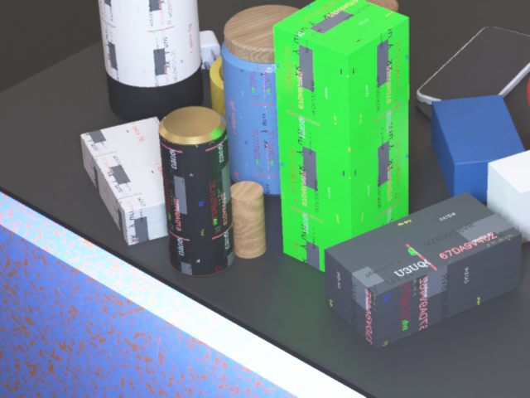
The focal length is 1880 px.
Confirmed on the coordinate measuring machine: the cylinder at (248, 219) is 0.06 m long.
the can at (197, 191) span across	0.05 m
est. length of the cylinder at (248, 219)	0.06 m
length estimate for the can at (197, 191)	0.13 m
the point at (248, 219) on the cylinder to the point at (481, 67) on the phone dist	0.34 m
